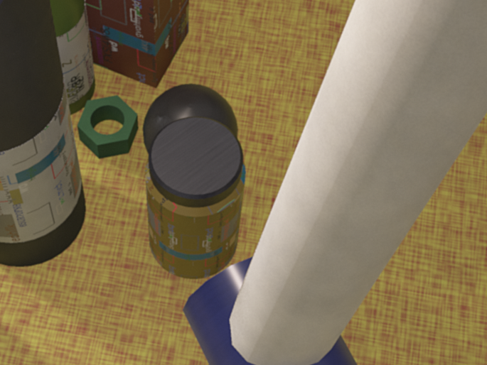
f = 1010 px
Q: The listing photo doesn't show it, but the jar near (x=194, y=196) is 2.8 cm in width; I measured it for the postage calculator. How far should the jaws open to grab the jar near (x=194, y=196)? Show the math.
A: True span ≈ 2.8 cm (as stated)
There's nothing to calculate: the width is 2.8 cm.
